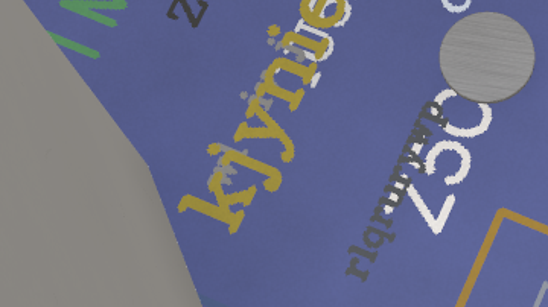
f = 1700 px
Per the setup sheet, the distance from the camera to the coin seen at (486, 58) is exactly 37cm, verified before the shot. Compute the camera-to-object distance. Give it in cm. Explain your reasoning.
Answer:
Depth ≈ 37.0 cm, as given
No estimate is needed, so the answer is 37.0 cm.
